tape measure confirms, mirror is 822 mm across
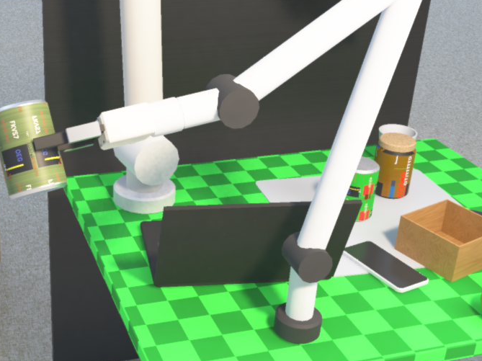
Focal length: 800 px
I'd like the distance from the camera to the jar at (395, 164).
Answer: Estimated at 1596 mm.
